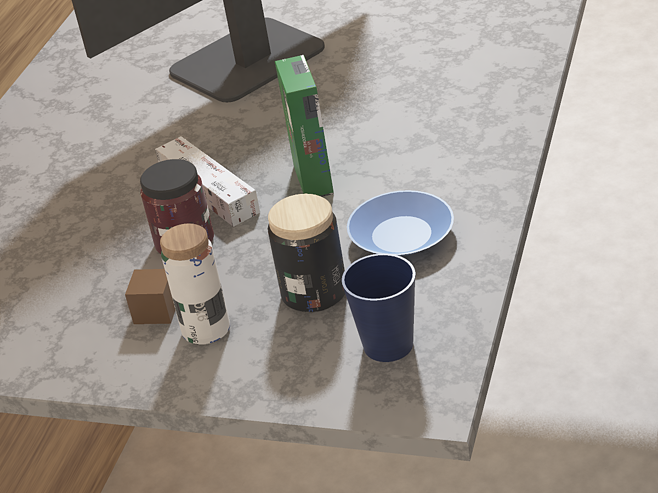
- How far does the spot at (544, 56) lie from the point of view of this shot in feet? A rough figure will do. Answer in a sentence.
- Measured from the camera, the spot at (544, 56) is 7 ft away.
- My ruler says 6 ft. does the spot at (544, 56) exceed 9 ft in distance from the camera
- No.
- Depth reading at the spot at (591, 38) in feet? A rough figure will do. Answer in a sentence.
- The z-distance from the camera to the spot at (591, 38) is 11 ft.
